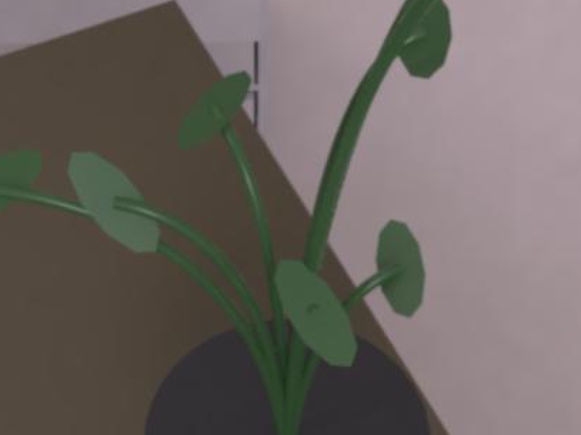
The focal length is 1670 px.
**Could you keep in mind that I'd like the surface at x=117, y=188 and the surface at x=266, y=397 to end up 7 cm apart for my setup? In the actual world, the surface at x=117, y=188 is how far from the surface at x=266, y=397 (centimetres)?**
About 13 cm apart.

